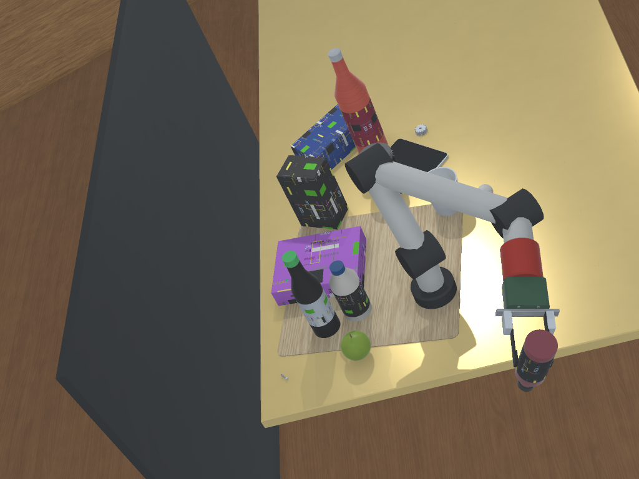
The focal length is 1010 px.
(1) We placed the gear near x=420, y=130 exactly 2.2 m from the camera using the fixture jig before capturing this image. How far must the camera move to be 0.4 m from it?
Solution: 1.8 m.
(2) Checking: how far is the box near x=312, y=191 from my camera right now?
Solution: ~2.02 m.
